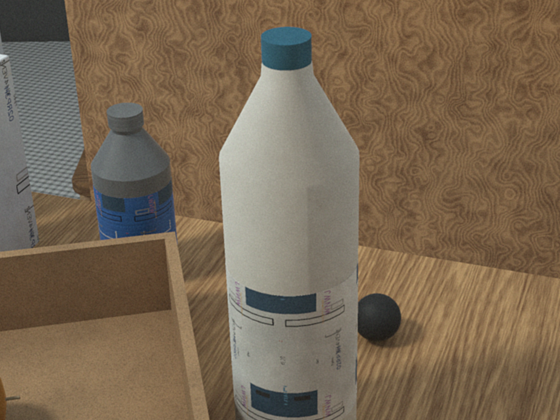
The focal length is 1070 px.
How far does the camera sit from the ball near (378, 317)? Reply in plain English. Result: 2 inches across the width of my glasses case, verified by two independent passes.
Roughly 33.7 inches.
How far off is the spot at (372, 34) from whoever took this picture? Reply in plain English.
Roughly 46.3 inches.
